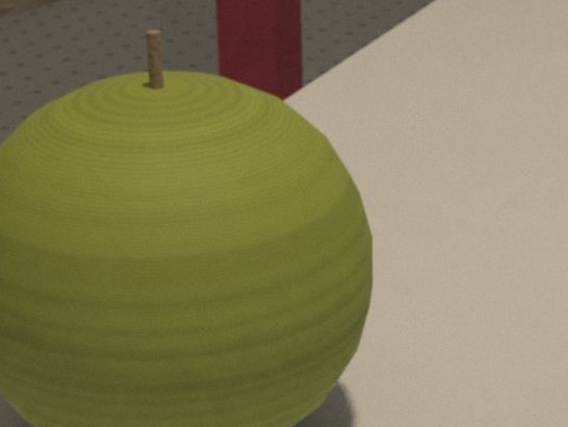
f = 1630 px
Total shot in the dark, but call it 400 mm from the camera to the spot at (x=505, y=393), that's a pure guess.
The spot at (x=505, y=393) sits 330 mm from the camera.
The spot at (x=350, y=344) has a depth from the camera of 294 mm.
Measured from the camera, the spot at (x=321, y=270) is 281 mm away.
